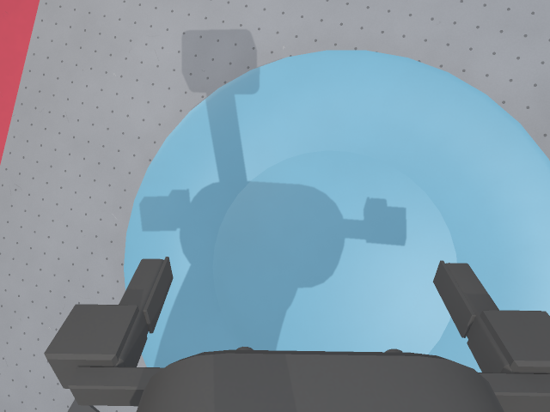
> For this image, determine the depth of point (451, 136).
187 millimeters
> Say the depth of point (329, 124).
204 millimeters
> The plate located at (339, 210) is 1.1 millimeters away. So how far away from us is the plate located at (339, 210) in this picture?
I think there's been a mix-up: it looks like 208 millimeters, not 1.1 millimeters.
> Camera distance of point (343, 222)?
207 millimeters
